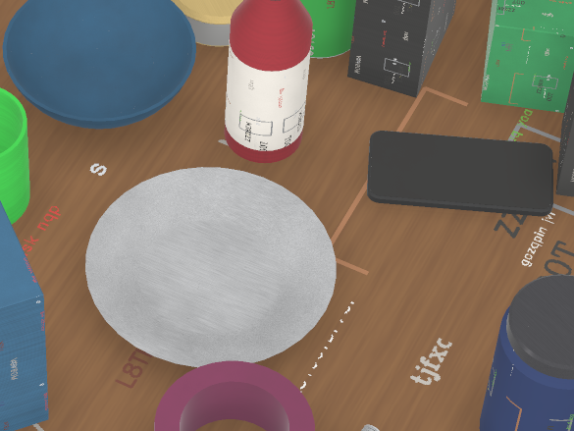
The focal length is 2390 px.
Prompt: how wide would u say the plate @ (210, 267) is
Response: Looks like 0.6 feet.

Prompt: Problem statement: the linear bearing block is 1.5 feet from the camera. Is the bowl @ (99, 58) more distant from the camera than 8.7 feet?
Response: no

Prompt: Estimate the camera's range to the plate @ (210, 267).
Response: It's roughly 5.9 feet from the lens.

